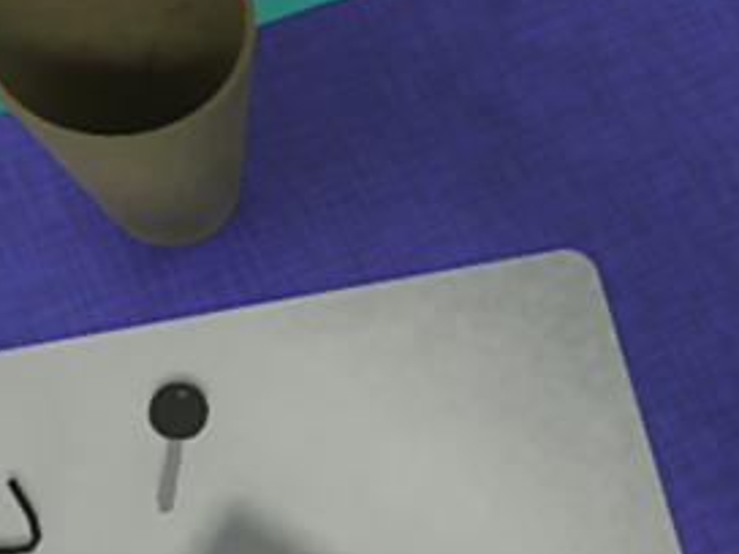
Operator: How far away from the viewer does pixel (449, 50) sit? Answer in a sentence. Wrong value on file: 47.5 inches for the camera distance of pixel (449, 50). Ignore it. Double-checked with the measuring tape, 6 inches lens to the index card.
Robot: Relative to the camera, pixel (449, 50) sits at a depth of 15.8 inches.
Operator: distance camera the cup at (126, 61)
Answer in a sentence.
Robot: The range from the camera to the cup at (126, 61) is 13.1 inches.
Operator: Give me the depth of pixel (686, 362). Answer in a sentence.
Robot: Measured from the camera, pixel (686, 362) is 13.9 inches away.
